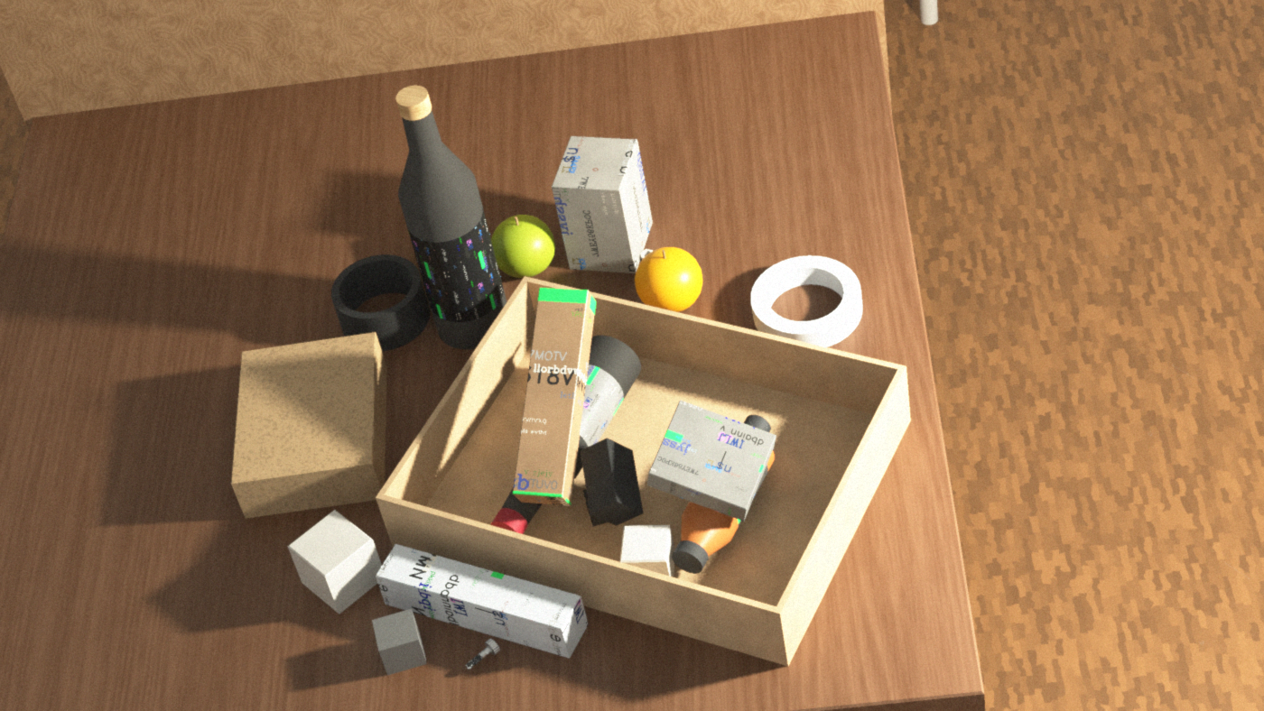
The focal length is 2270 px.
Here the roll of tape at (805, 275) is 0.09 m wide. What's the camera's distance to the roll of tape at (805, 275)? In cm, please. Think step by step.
Real size = 9.0 cm (as stated)
Endpoints: (754, 285), (861, 310)
Size in the image = √((861 − 754)² + (310 − 285)²) = 110 px
Depth = focal length × real size / size in the image = 2270 × 9.0 / 110 = 185.7 cm
